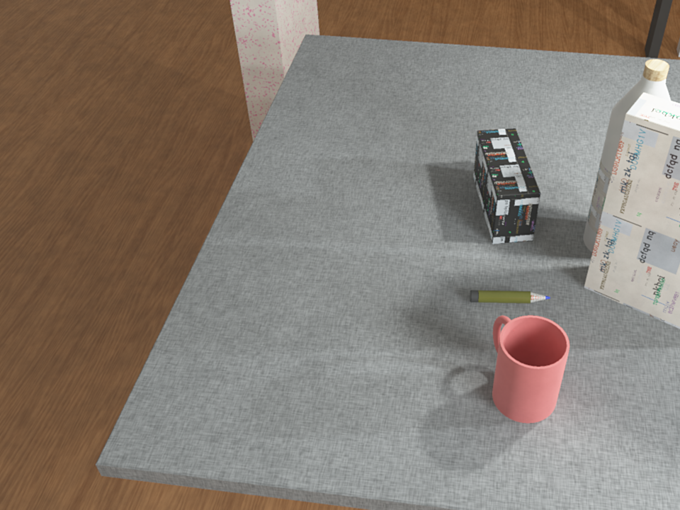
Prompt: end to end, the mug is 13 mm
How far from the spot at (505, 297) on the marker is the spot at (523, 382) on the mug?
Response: approximately 21.1 cm

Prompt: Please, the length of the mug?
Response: 13 mm can't be right. It looks like about 13.3 cm.

